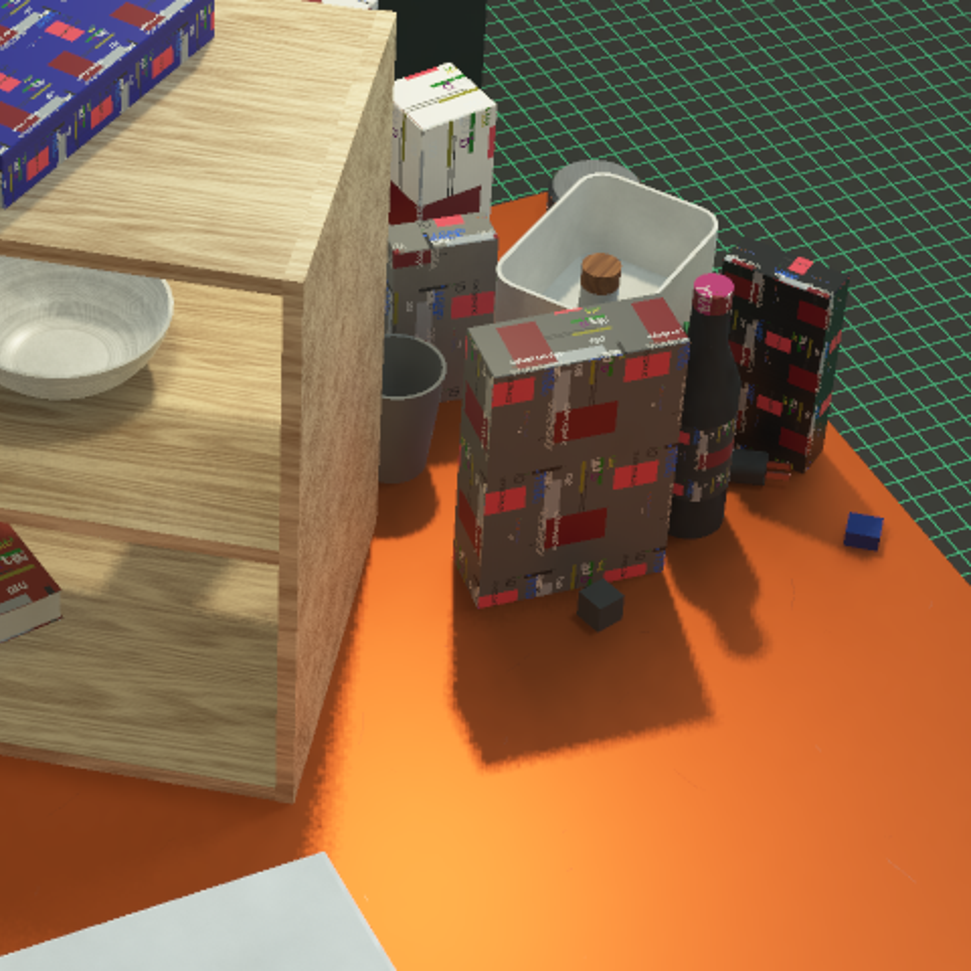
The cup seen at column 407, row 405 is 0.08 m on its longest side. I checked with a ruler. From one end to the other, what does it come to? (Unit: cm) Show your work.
Physical span = 8.0 cm (given)
Answer: 8.0 cm
